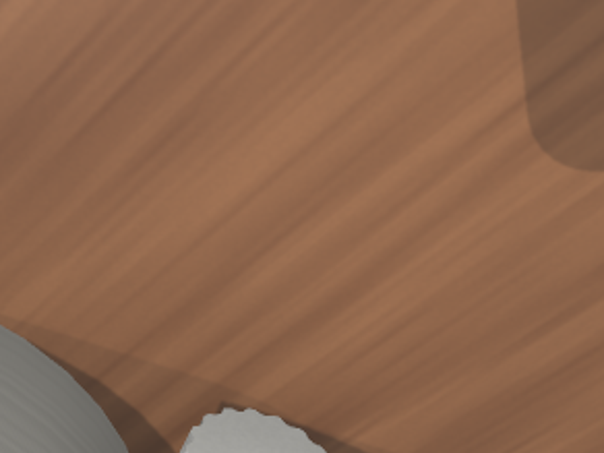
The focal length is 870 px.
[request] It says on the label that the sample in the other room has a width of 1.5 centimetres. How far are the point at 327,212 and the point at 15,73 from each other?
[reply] About 4.2 centimetres.
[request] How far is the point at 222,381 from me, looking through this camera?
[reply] 12.6 centimetres.
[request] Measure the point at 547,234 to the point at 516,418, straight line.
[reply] Looks like 3.1 centimetres.
